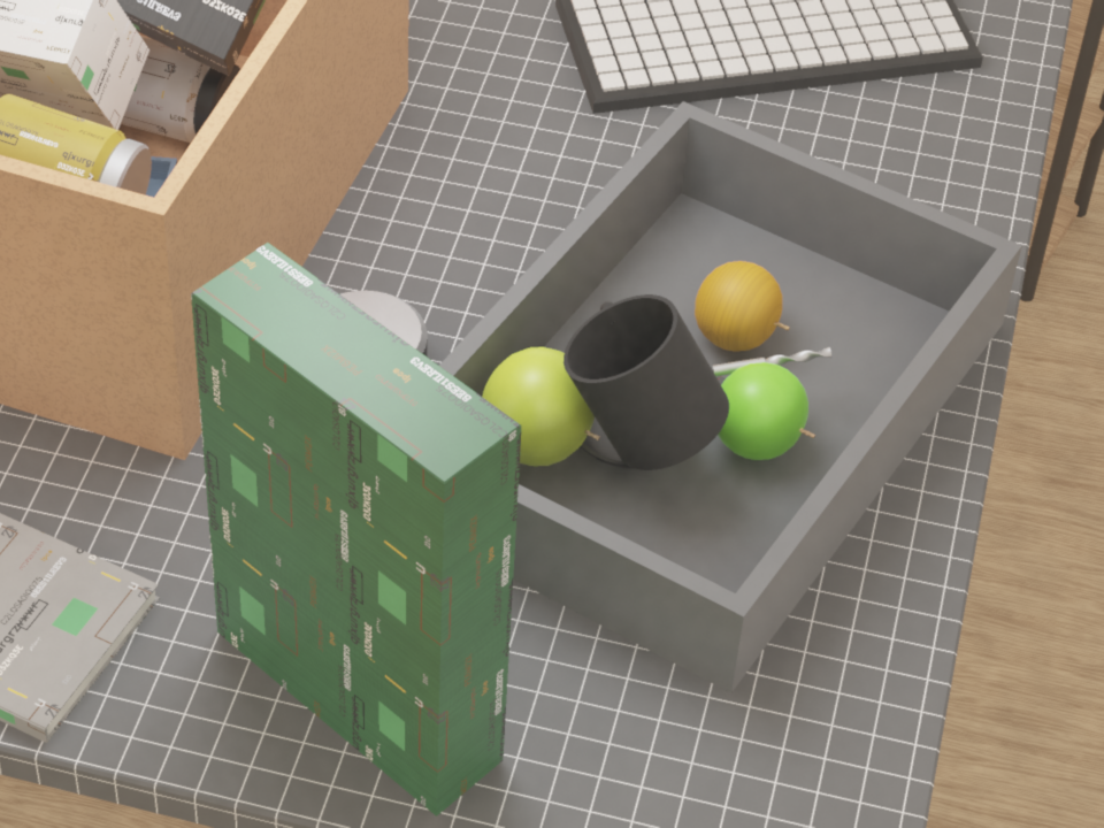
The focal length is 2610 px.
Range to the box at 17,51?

5.5 feet.

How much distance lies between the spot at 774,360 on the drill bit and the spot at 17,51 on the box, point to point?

1.7 feet.

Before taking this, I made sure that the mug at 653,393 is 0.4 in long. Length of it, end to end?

0.4 in can't be right. It looks like about 0.4 feet.

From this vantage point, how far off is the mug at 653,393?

5.2 feet.

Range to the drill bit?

5.6 feet.

